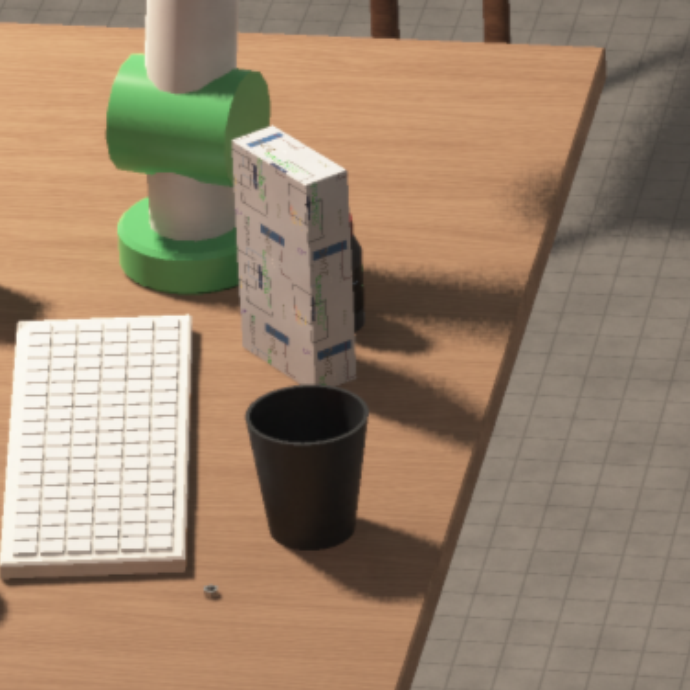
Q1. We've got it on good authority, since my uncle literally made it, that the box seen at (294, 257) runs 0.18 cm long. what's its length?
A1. It looks closer to 0.18 m, so I'd double-check that 0.18 cm.

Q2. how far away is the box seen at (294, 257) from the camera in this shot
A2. Around 4.74 m.

